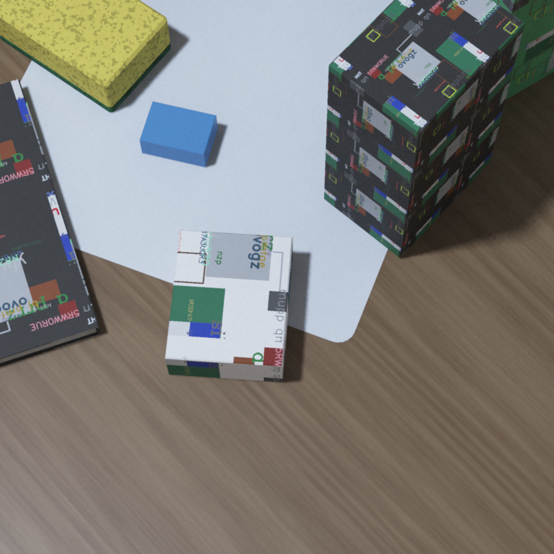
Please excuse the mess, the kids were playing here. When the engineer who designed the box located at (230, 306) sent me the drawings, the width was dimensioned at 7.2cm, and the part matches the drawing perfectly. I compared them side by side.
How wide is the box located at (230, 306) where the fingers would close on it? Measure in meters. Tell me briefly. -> 0.072 meters wide.
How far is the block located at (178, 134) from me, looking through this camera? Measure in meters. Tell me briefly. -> 0.985 meters.
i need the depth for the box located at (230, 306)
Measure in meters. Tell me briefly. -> The depth is 0.924 meters.
